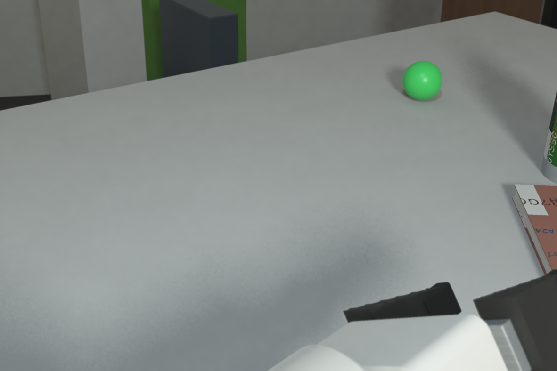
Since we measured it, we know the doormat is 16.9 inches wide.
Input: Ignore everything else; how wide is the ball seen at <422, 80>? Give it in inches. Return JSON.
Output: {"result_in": 1.6}
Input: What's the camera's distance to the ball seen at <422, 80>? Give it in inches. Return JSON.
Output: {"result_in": 31.6}
